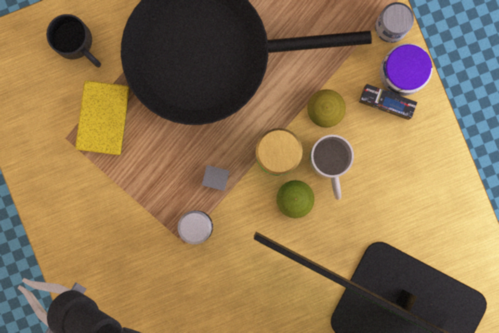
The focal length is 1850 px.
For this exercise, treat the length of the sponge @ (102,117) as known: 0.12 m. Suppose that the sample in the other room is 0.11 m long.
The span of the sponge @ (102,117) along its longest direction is 0.12 m.
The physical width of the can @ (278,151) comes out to 0.08 m.
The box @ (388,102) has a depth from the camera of 3.16 m.
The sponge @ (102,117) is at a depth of 3.21 m.
